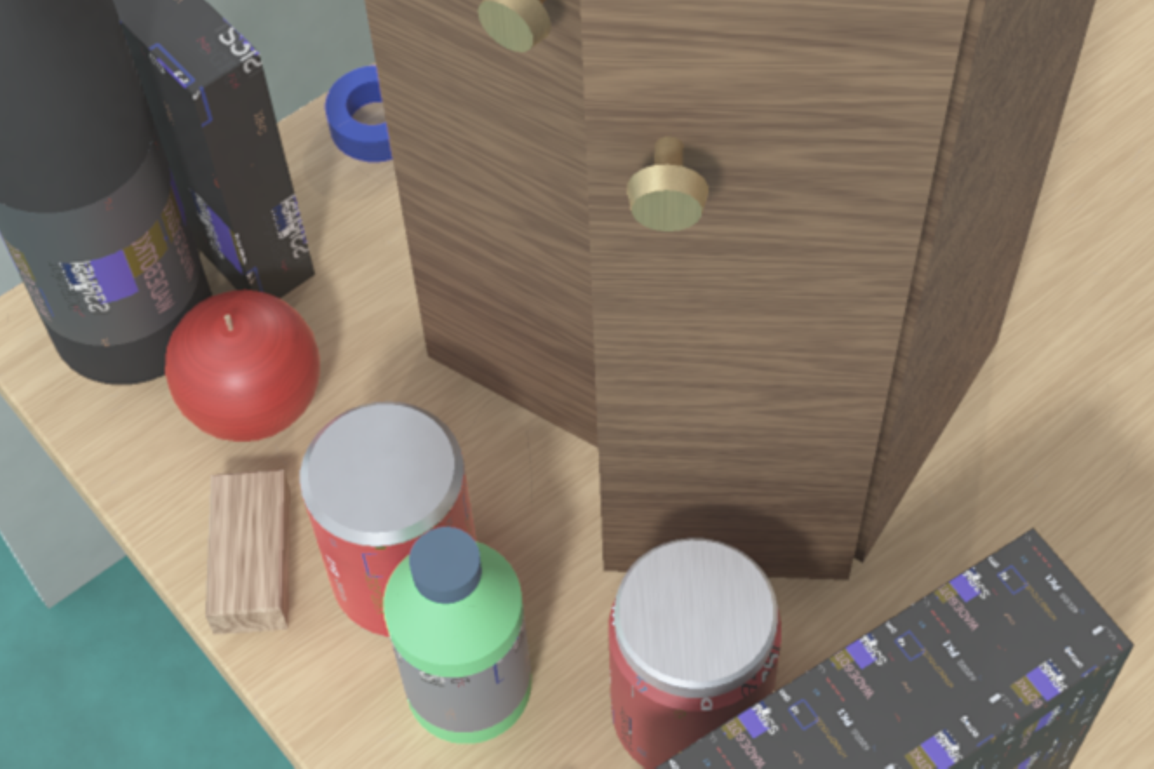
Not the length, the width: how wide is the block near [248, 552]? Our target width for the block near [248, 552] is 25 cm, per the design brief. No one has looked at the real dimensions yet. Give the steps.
Depth ≈ 95.7 cm
Edges: (208, 551), (288, 553)
Size in the image = √((288 − 208)² + (553 − 551)²) = 80 px
Focal length ≈ 1960 px
Real size = depth × size in the image / focal length = 95.7 × 80 / 1960 = 3.9 cm
